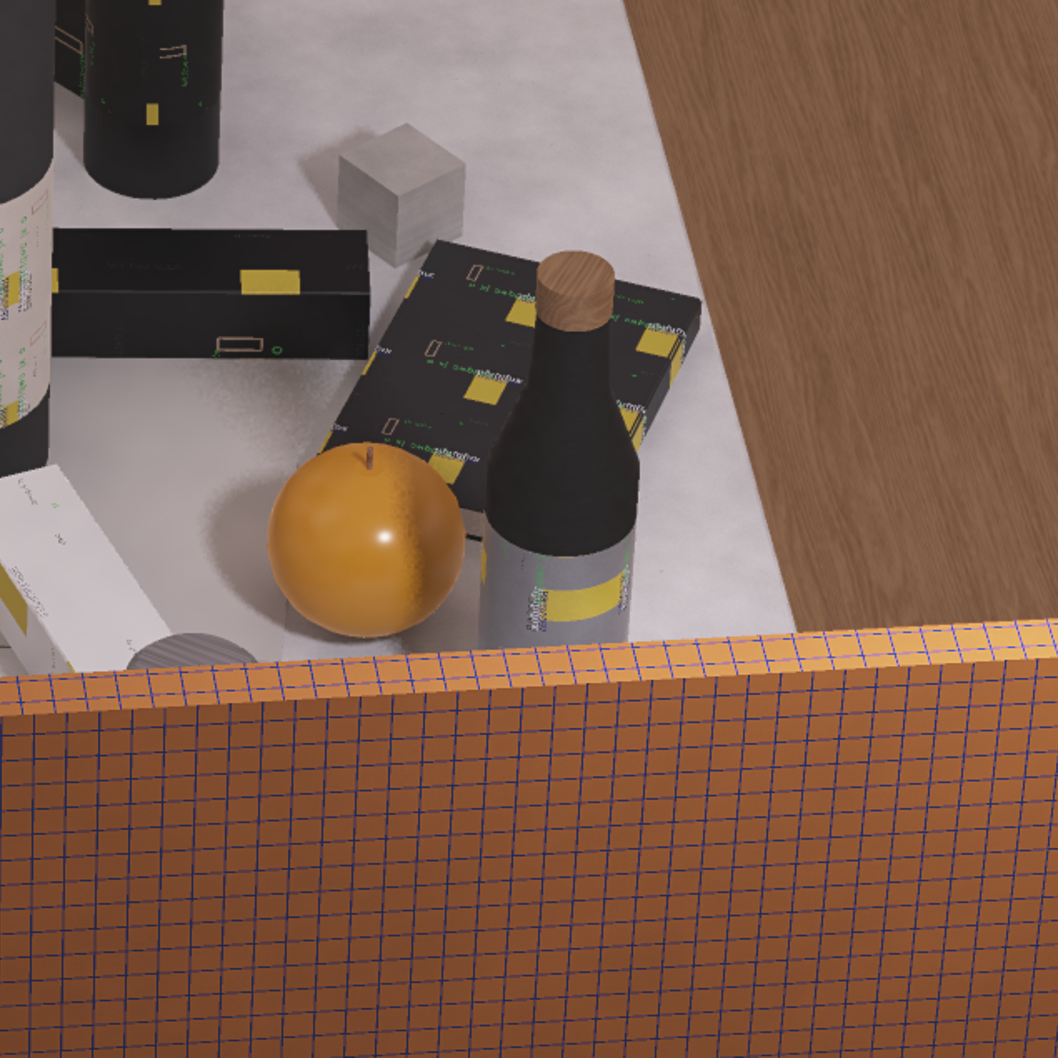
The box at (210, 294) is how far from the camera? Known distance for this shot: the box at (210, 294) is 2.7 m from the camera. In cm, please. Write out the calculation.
Depth: about 270.0 cm, as given
There's nothing to calculate: the depth is 270.0 cm.
